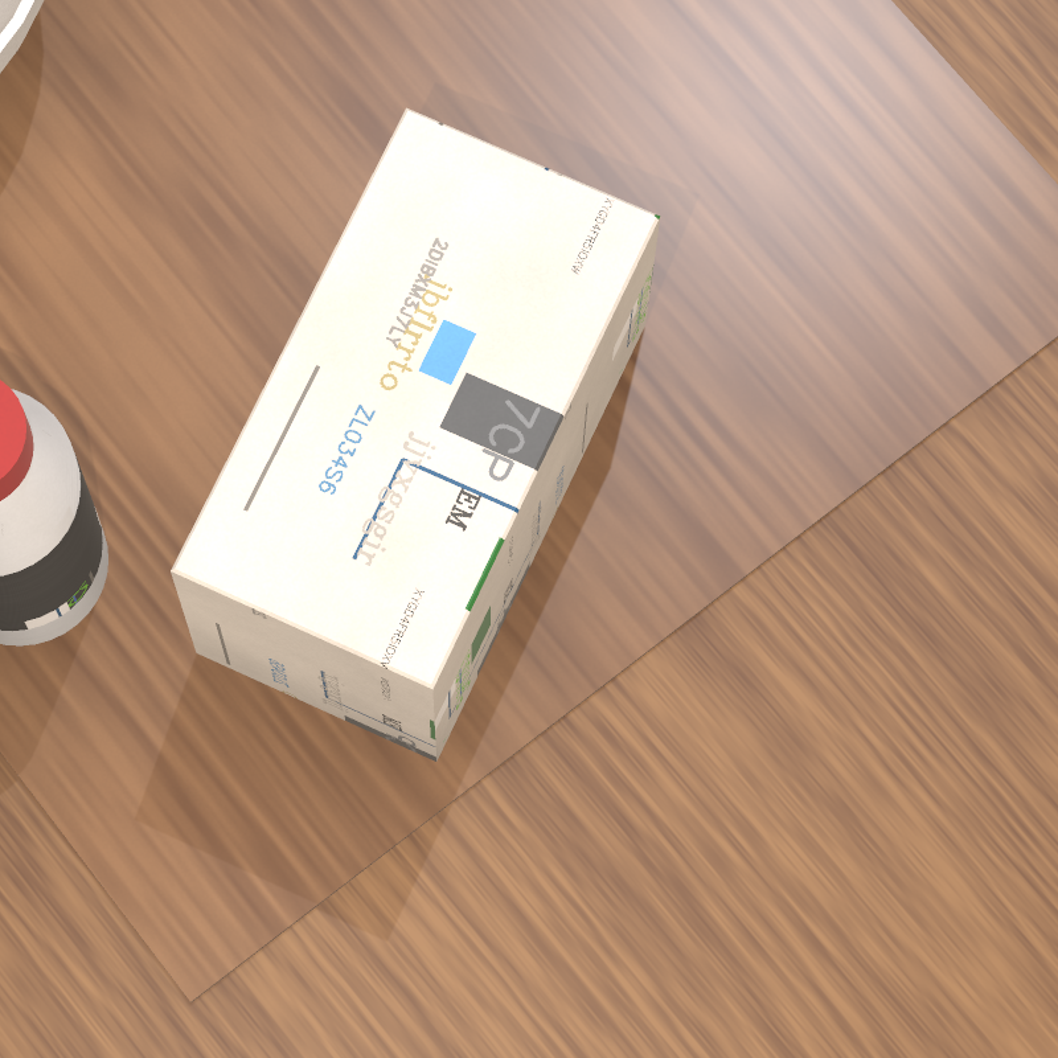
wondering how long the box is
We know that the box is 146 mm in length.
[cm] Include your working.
True size = 14.6 cm (as stated)
There's nothing to calculate: the length is 14.6 cm.
